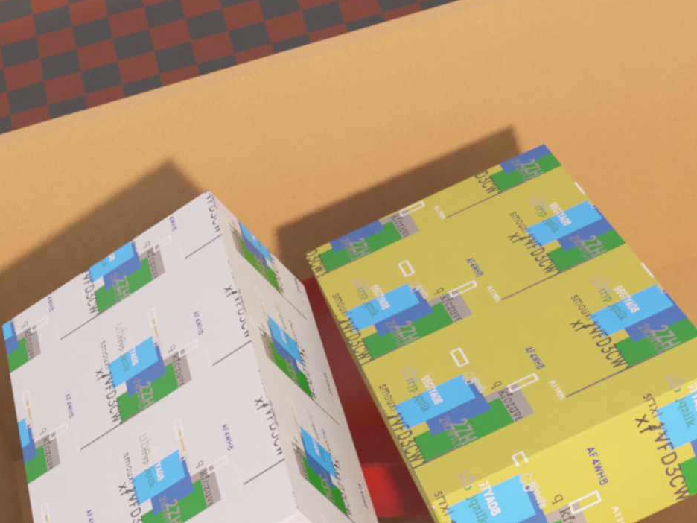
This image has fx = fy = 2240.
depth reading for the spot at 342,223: 91.2 cm
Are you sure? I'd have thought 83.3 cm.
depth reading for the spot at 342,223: 91.2 cm
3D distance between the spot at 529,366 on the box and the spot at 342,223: 21.2 cm
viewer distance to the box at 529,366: 71.5 cm
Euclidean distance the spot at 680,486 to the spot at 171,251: 19.6 cm
